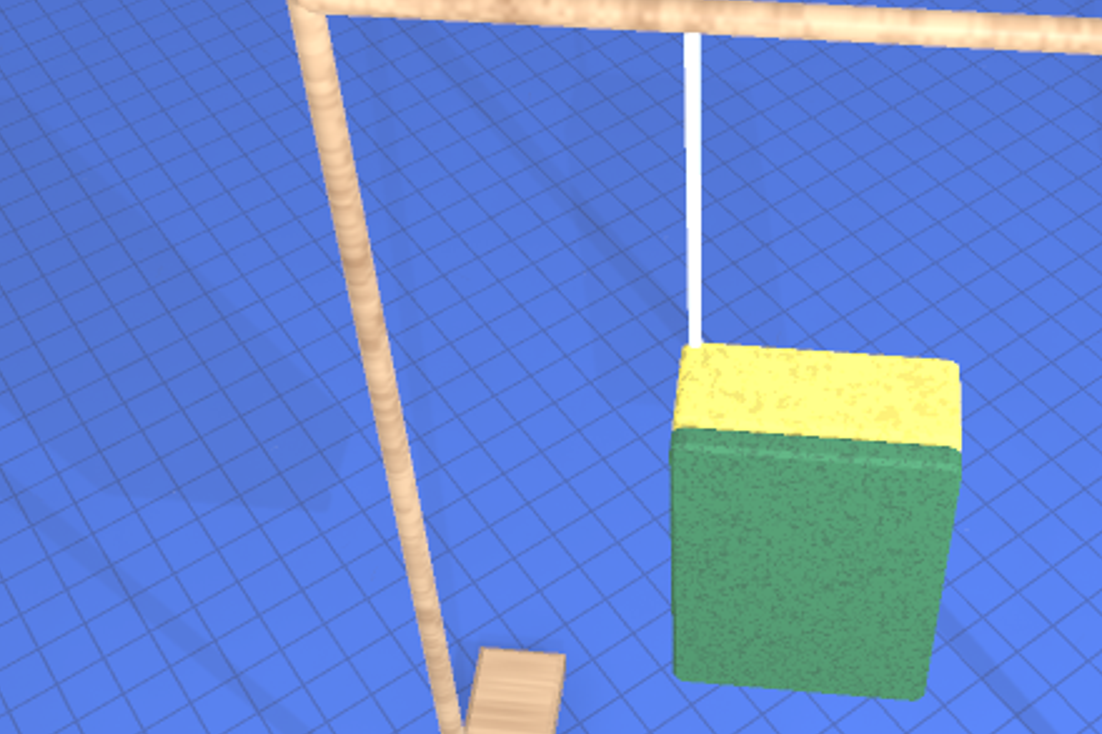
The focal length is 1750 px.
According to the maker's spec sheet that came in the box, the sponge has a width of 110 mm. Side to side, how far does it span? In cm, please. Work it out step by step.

Actual span ≈ 11.0 cm, as given
Answer: 11.0 cm
